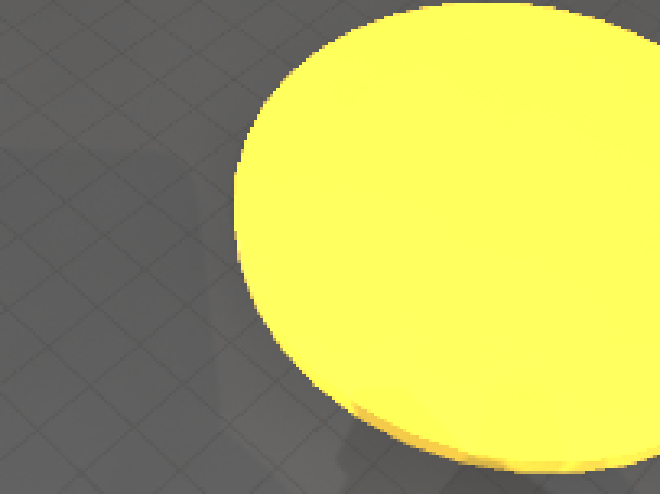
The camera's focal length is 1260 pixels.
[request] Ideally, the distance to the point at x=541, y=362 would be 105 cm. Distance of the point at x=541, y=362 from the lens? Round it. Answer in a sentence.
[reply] That's 21 cm.
